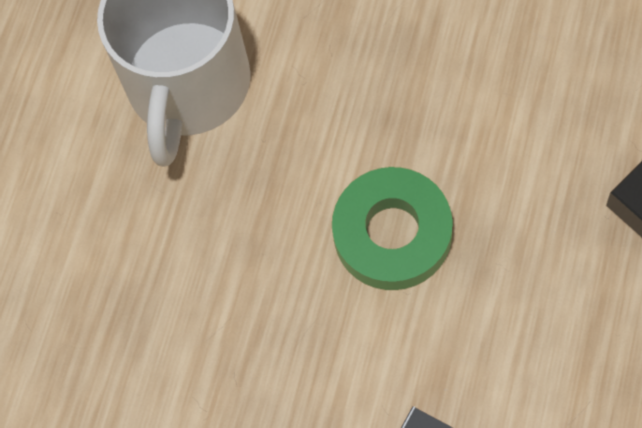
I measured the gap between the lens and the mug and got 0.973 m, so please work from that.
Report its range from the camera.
0.973 m
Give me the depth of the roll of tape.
0.918 m
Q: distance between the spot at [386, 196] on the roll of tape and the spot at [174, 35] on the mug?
0.178 m
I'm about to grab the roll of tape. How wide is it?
0.071 m
